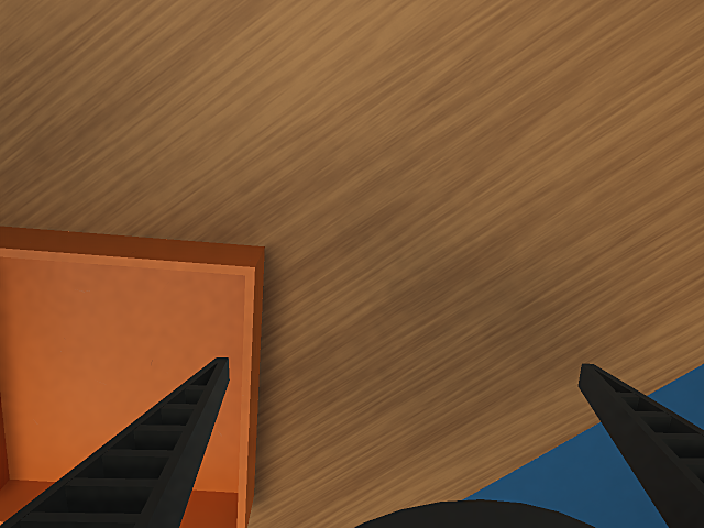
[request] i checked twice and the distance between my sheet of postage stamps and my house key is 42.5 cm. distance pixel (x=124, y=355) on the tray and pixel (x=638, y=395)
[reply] 25.7 cm
